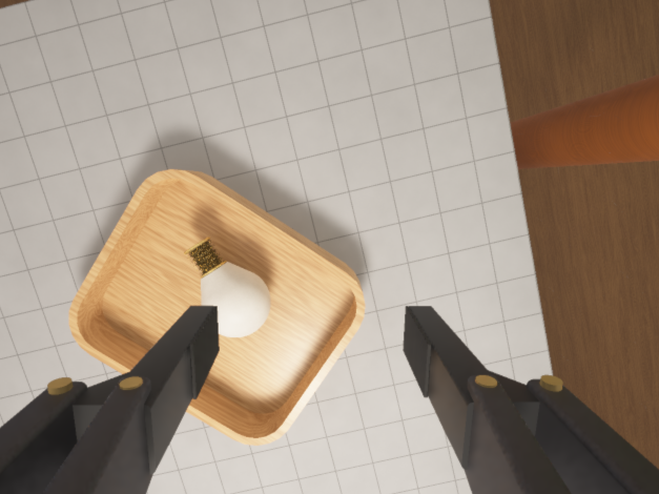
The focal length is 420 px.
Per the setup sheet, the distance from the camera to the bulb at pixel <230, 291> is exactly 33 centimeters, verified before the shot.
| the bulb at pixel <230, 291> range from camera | 33 centimeters |
